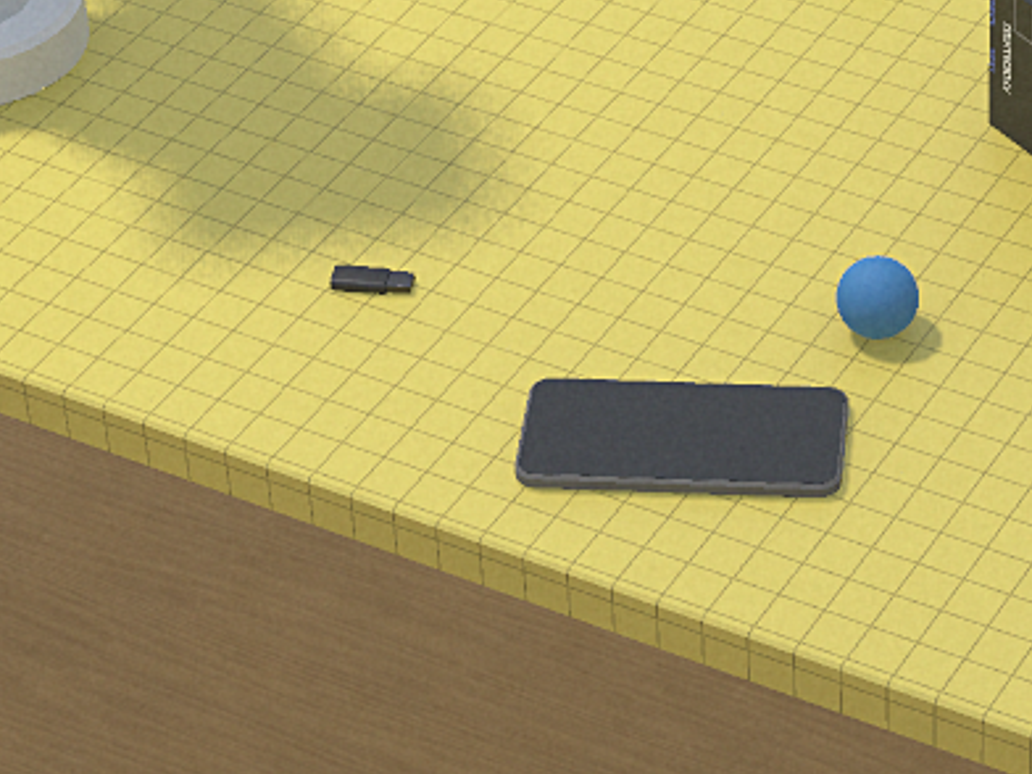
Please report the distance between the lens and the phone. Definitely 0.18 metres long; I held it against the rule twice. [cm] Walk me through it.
True size: about 18.0 cm (as stated)
Edge pixels: (523, 431), (844, 443)
Size in pixels = sqrt((844 - 523)^2 + (443 - 431)^2) = 321 px
Focal length: about 4170 px
Depth = focal length * true size / size in pixels = 4170 * 18.0 / 321 = 233.8 cm
